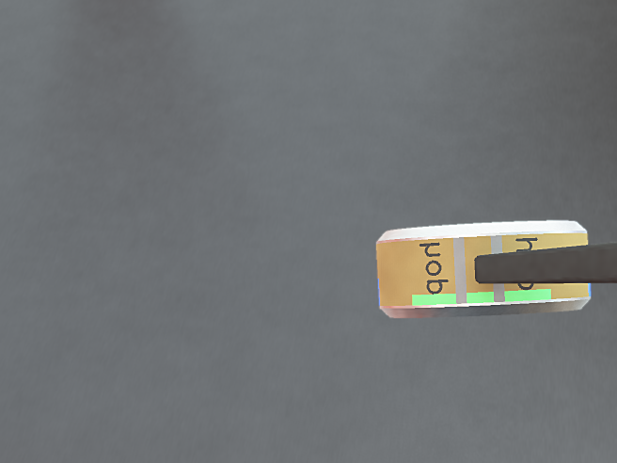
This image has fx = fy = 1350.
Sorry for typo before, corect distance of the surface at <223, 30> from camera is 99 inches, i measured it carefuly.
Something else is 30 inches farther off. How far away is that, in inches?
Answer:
That comes to 129 inches.
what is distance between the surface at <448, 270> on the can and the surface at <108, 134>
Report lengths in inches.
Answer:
71.1 inches
